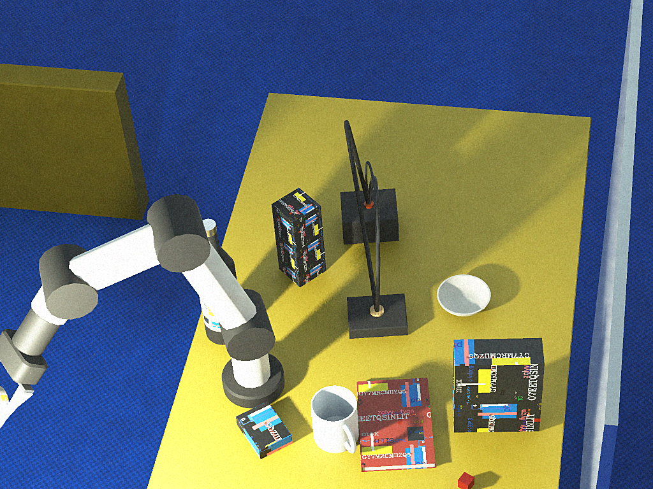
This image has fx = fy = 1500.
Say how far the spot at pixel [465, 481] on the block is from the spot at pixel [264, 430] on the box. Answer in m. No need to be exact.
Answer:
Around 0.4 m, point to point.
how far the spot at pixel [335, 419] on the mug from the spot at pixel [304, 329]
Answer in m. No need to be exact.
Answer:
~0.2 m
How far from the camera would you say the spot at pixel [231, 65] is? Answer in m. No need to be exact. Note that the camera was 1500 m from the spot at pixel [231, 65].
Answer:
About 4.9 m, going by the photo. Is 1500 m a typo?
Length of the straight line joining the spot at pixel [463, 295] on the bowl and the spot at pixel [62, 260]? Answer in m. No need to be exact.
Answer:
~0.8 m
